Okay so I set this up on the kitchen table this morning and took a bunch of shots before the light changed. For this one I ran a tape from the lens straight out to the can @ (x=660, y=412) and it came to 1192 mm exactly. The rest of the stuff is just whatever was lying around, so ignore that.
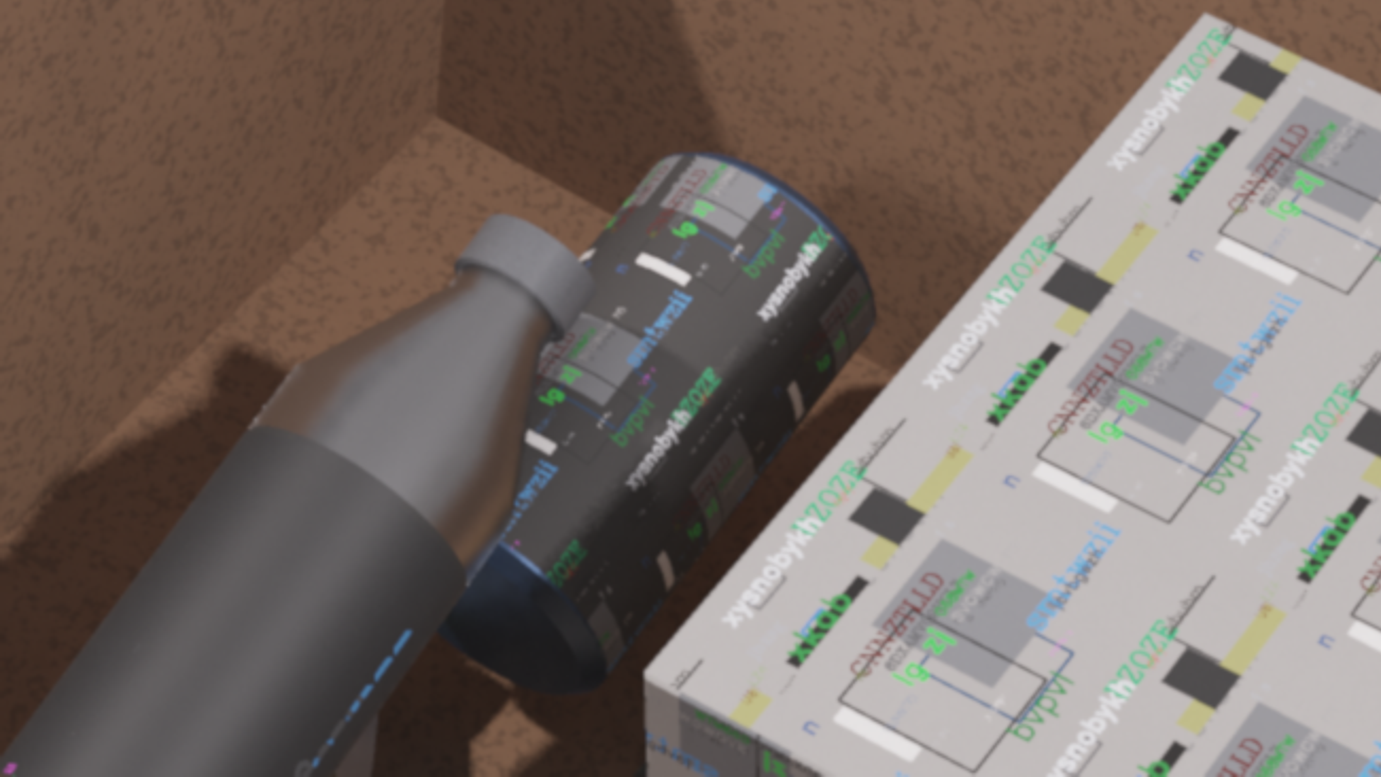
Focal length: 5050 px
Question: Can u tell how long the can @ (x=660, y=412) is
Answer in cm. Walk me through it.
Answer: Distance from the camera = 119.2 cm (given)
Edge pixels: (456, 648), (801, 196)
Apparent size = √((801 − 456)² + (648 − 196)²) = 569 px
Actual size = distance from the camera × apparent size / focal length = 119.2 × 569 / 5050 = 13.4 cm
